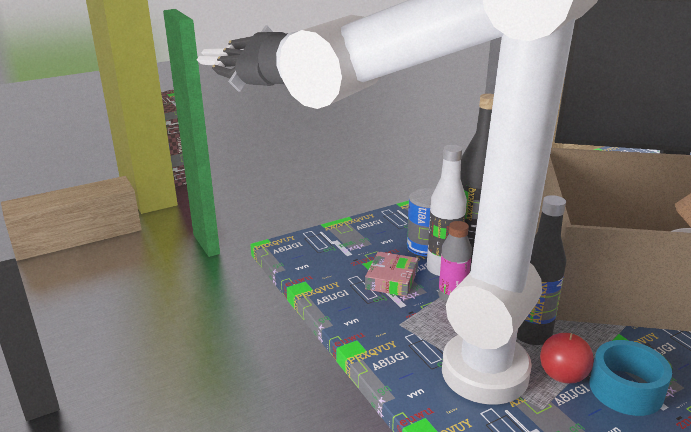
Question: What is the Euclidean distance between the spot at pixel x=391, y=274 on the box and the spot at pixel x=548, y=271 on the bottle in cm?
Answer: 28.1

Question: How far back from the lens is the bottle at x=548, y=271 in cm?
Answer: 92.1

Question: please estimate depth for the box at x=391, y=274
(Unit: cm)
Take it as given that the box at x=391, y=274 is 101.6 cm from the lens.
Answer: 101.6

